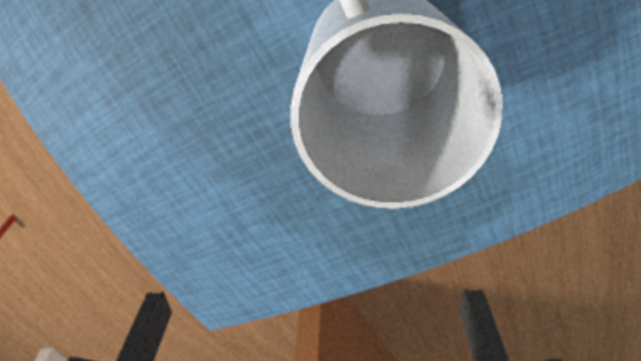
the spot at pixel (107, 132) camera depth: 27.7 cm
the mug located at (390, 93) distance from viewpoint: 24.5 cm
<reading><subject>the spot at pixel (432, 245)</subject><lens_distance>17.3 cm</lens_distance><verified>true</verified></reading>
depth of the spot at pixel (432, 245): 17.3 cm
